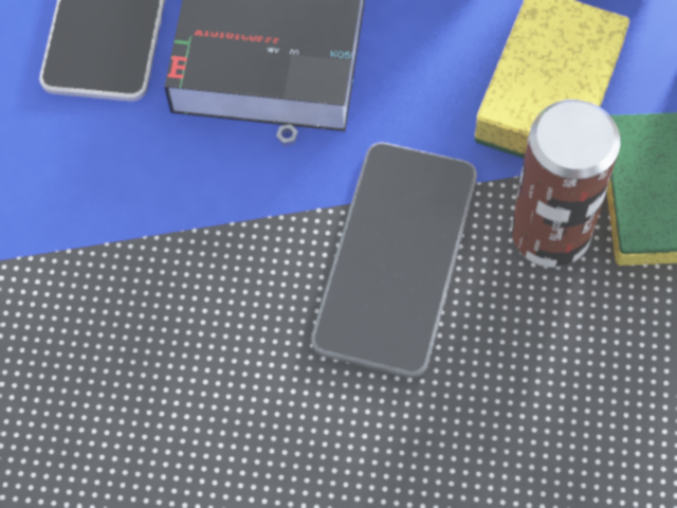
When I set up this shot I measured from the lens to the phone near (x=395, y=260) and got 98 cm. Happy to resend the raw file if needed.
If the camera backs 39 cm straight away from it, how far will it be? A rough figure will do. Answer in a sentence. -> It works out to 137 cm.
